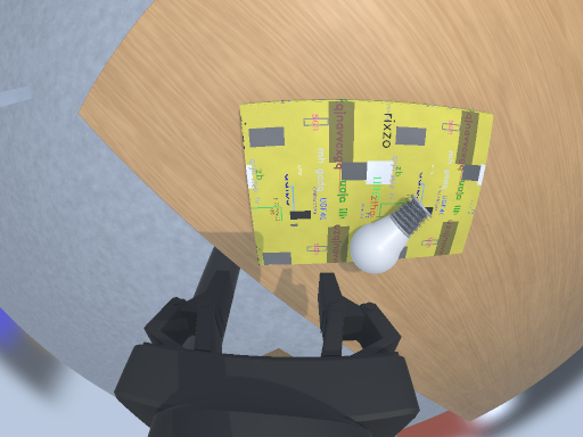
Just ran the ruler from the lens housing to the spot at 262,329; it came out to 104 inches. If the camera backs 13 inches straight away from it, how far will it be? 117 inches.
